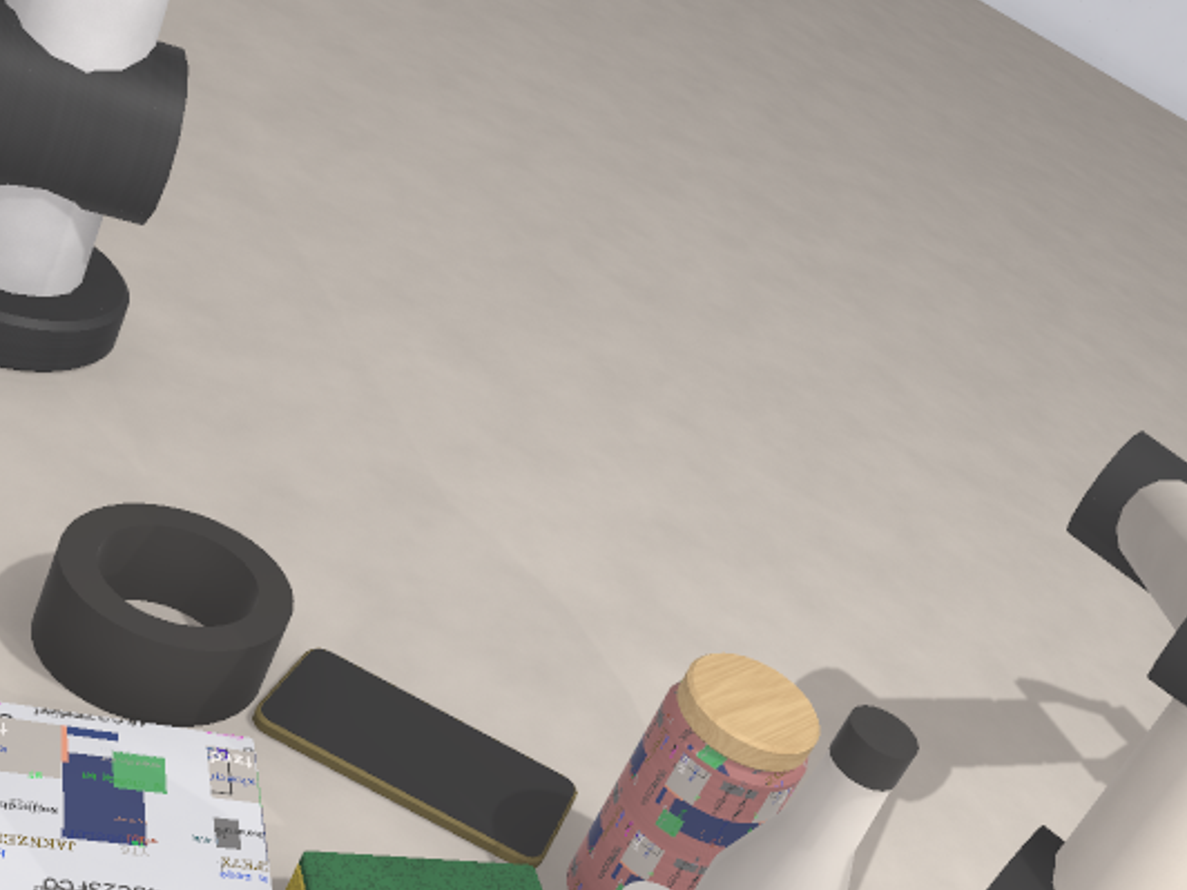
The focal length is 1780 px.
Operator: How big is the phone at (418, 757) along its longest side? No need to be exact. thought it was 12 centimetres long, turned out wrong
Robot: 16 centimetres
